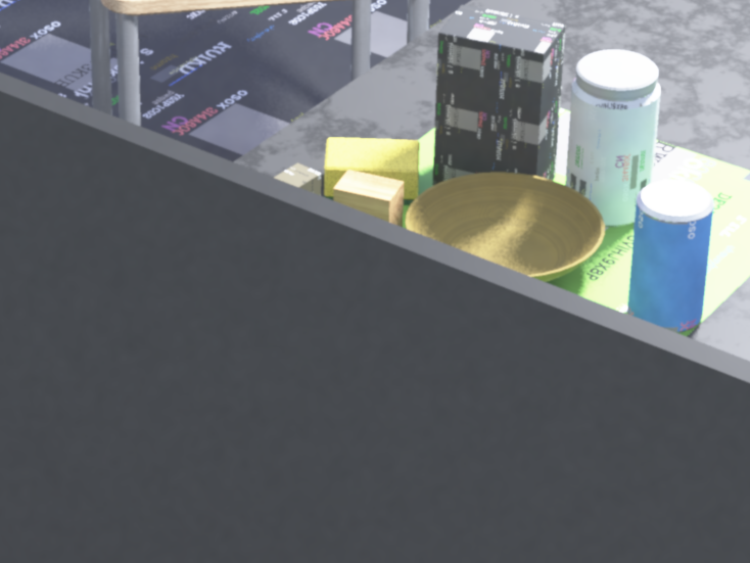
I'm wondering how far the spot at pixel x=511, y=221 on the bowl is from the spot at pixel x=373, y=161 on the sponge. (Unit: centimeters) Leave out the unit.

14

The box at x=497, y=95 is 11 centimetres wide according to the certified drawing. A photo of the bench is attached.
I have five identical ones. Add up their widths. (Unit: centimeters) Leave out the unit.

55

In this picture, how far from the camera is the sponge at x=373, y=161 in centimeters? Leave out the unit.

257

